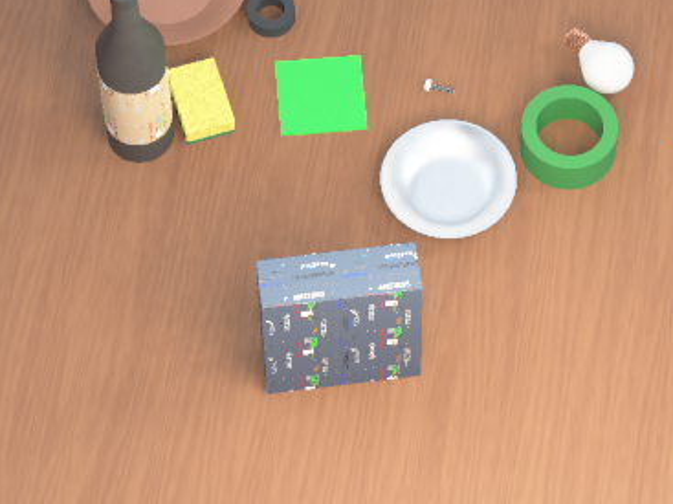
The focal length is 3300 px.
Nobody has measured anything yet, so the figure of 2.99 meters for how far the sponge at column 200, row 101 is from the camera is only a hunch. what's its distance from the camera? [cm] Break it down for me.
Real size ≈ 5.6 cm
Edges: (176, 108), (224, 93)
Apparent size = √((224 - 176)² + (108 - 93)²) = 50 px
Depth = focal length × real size / apparent size = 3300 × 5.6 / 50 = 369.6 cm
